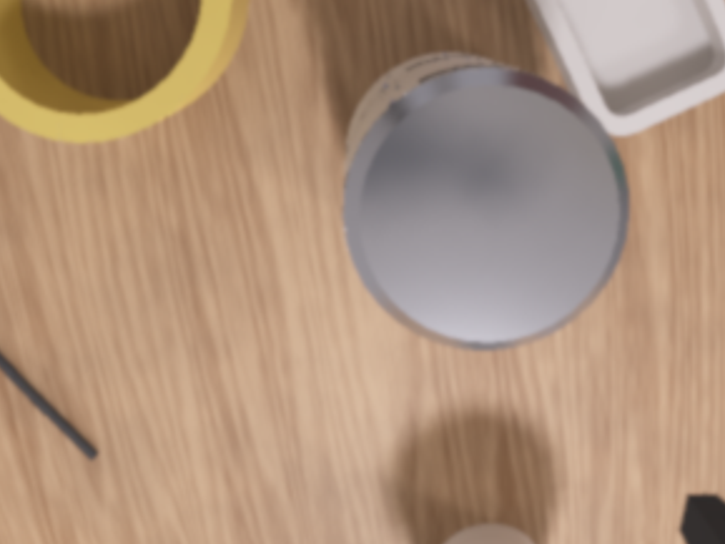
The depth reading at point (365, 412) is 36.3 cm.
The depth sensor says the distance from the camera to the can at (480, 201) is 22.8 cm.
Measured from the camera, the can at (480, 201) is 22.8 cm away.
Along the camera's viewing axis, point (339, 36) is 32.3 cm out.
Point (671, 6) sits 31.7 cm from the camera.
